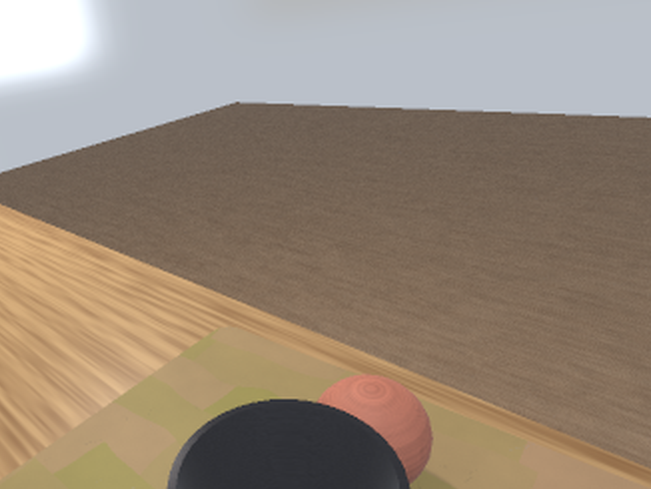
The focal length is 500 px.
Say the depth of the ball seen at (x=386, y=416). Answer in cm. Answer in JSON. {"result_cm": 21.7}
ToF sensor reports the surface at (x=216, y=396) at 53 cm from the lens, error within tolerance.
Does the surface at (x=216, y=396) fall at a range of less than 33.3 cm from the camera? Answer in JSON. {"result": false}
